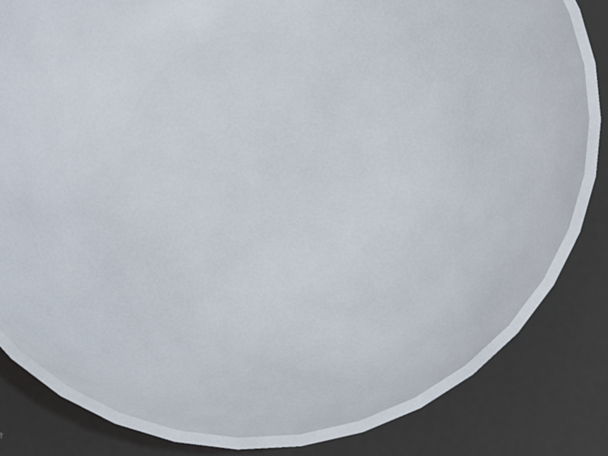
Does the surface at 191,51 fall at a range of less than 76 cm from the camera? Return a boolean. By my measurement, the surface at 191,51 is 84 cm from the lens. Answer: false
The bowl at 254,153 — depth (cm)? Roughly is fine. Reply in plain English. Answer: Measured from the camera, the bowl at 254,153 is 83 cm away.
